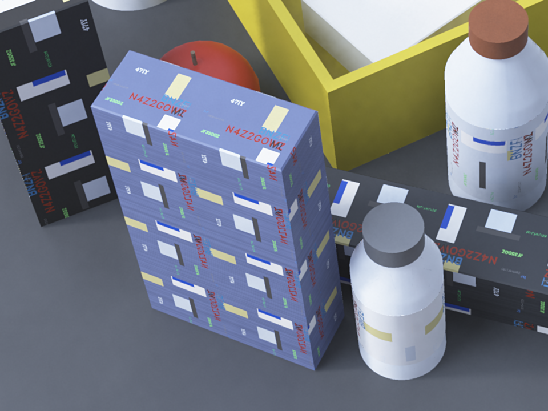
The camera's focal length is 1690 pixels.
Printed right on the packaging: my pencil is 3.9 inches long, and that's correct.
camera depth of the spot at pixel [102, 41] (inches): 41.3
